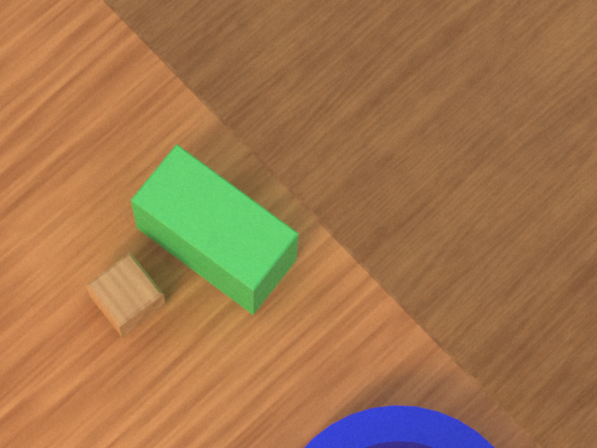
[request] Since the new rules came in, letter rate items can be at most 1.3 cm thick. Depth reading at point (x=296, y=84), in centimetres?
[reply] I'd say 151.9 cm.
